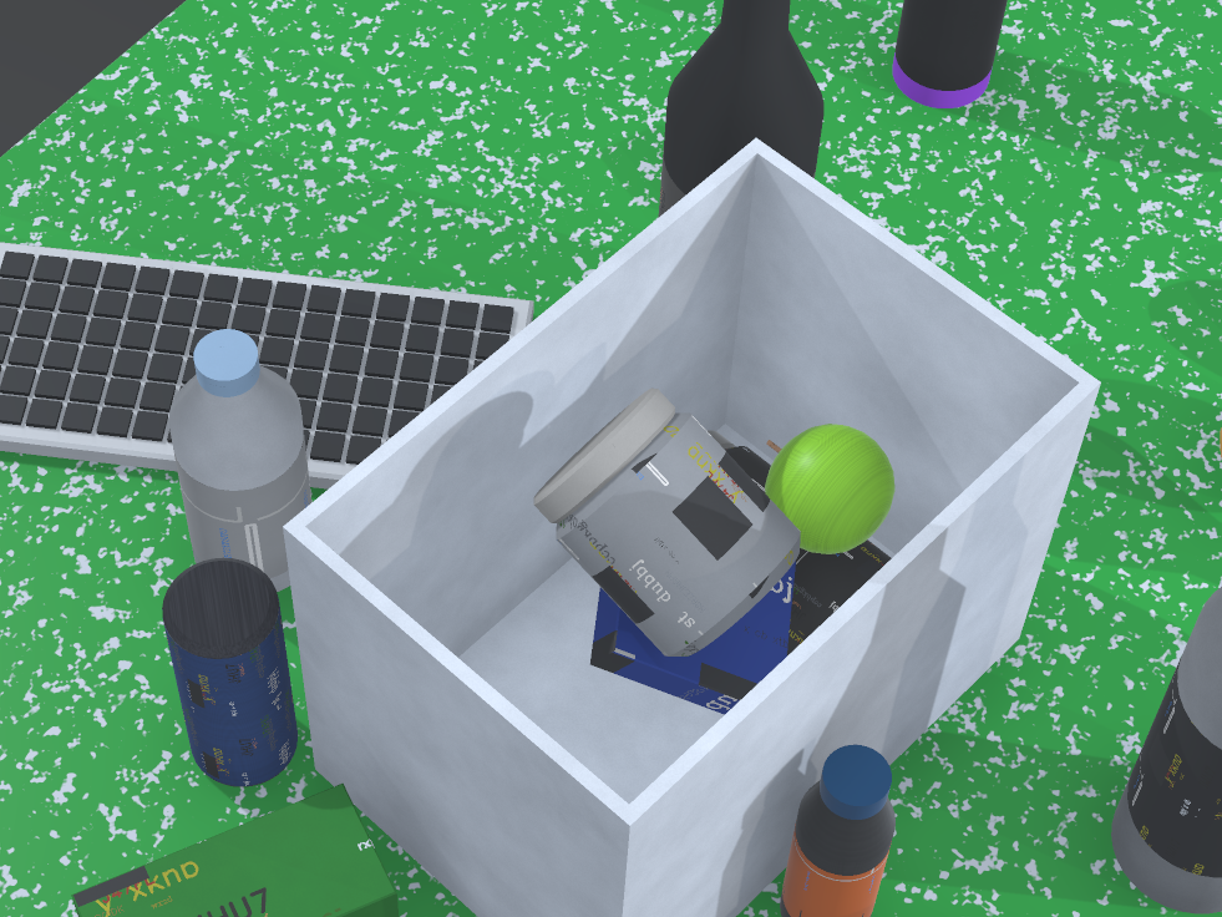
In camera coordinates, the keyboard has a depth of 1.43 metres.
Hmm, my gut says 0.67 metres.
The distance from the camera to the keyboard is 1.43 metres.
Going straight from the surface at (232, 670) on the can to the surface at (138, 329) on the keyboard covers 0.3 metres.
